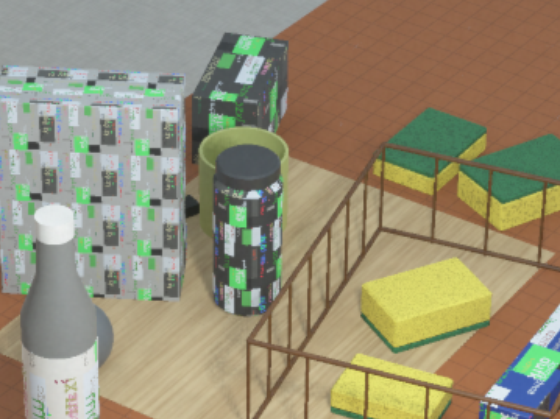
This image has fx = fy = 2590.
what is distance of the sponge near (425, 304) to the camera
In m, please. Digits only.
2.24
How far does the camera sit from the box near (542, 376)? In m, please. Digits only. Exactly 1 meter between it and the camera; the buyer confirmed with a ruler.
1
